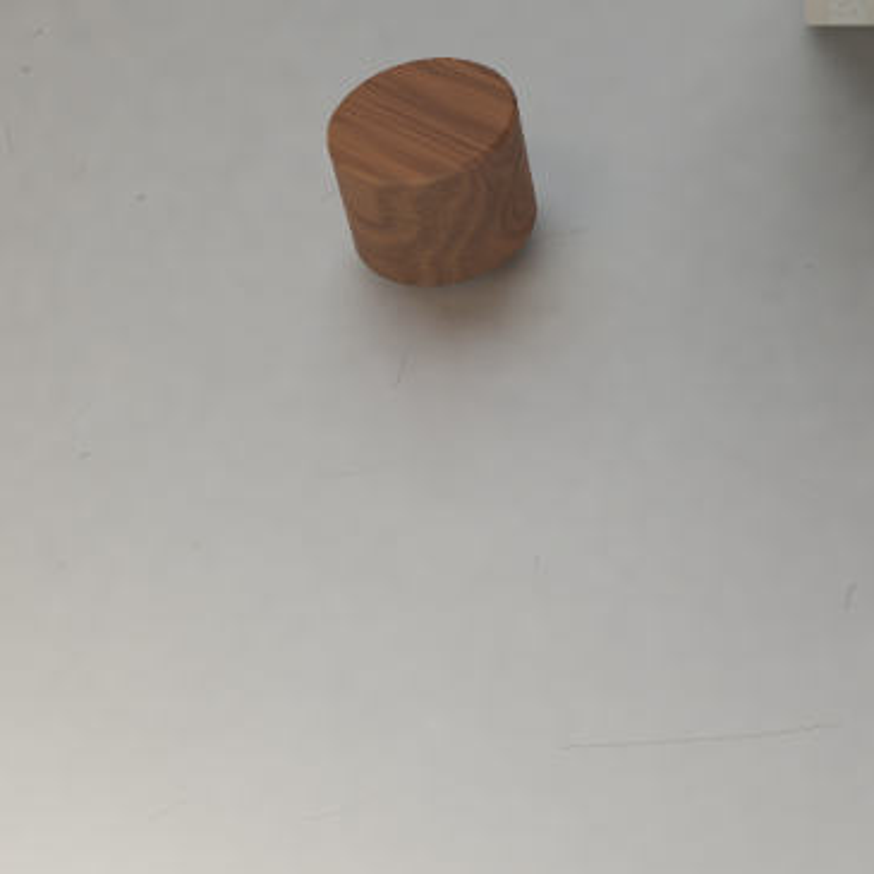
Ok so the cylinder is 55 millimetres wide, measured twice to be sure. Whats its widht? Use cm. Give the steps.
Real size ≈ 5.5 cm (from the question)
Answer: 5.5 cm
